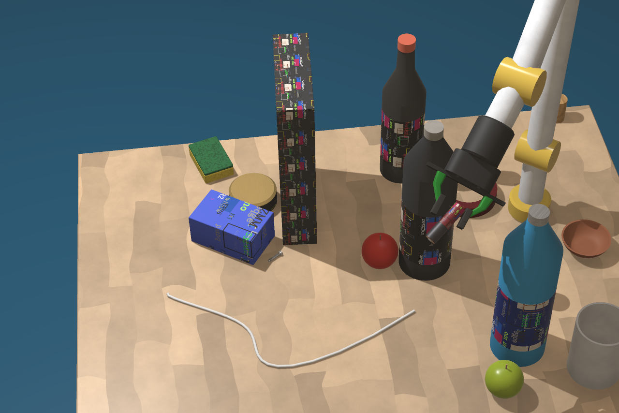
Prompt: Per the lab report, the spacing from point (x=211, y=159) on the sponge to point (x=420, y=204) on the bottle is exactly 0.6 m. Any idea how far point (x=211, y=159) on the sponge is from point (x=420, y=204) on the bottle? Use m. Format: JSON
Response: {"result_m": 0.6}

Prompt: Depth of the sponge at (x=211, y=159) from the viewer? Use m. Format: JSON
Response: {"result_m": 2.92}

